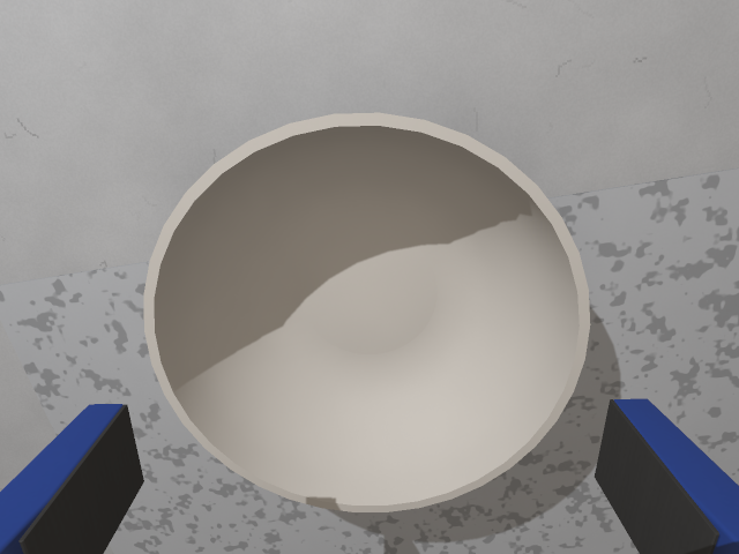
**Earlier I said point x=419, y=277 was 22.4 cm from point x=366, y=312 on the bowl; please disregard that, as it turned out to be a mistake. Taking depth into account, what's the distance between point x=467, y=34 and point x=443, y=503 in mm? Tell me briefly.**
Point x=467, y=34 and point x=443, y=503 are 187mm apart.

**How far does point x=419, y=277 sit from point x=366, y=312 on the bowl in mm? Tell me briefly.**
As the crow flies, point x=366, y=312 on the bowl to point x=419, y=277 is 23mm.

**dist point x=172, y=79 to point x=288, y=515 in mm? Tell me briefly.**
From point x=172, y=79 to point x=288, y=515 it is 185mm.

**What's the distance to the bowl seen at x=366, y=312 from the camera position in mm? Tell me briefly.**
The camera is separated from the bowl seen at x=366, y=312 by 178mm.

